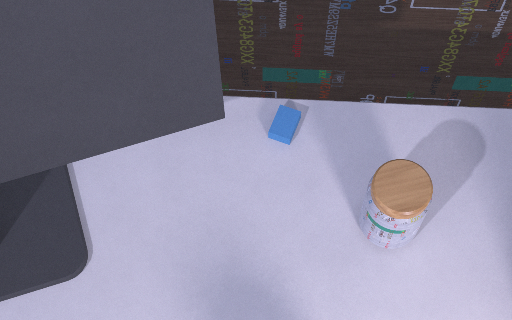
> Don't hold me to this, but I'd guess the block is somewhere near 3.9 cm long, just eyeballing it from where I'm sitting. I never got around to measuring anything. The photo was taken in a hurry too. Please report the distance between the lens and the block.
approx. 84.5 cm
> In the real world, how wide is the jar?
approx. 5.8 cm
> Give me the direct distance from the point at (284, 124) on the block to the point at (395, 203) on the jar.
approx. 17.8 cm
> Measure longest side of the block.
approx. 3.8 cm
